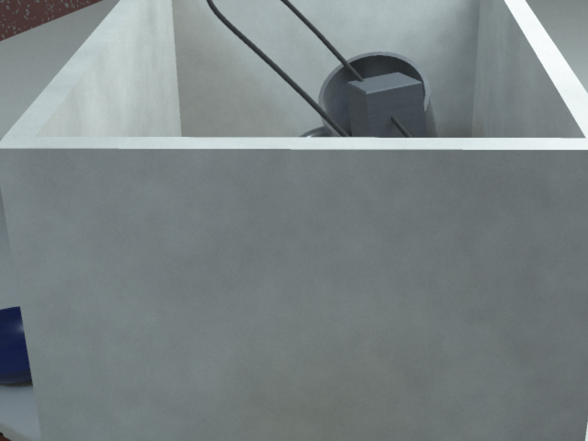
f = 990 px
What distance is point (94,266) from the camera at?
436 millimeters
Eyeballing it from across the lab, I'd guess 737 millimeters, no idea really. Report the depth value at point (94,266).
436 millimeters
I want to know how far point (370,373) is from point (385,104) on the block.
188 millimeters
